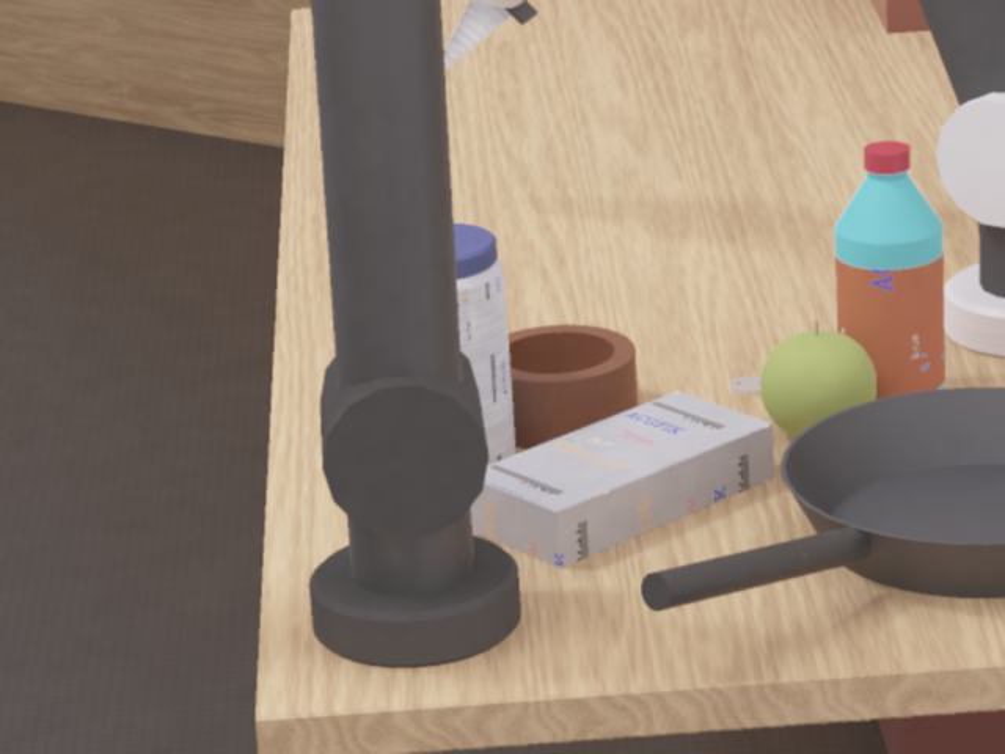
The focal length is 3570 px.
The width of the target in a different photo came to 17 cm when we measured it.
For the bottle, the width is 7 cm.
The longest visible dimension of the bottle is 16 cm.
